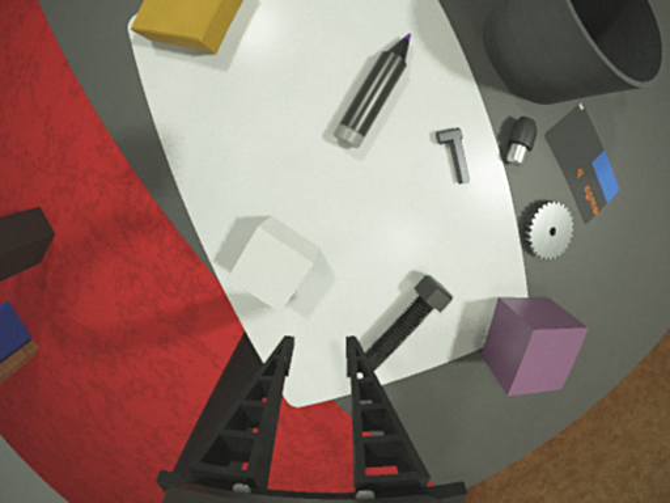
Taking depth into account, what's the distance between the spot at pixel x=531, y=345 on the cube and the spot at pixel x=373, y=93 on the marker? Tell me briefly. Looks like 18.5 cm.
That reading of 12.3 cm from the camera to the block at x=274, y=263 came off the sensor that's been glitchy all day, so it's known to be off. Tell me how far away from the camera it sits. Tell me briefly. About 17.4 cm.
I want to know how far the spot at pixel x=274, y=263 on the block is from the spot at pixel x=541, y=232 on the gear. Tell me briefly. Around 18.6 cm, point to point.
